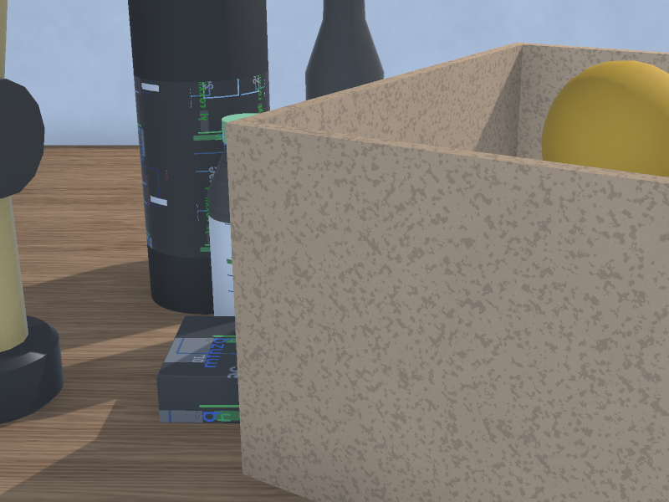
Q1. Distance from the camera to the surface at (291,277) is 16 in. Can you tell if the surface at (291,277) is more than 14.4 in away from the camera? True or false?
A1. true

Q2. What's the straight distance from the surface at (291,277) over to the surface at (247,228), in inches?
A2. 1.1 in

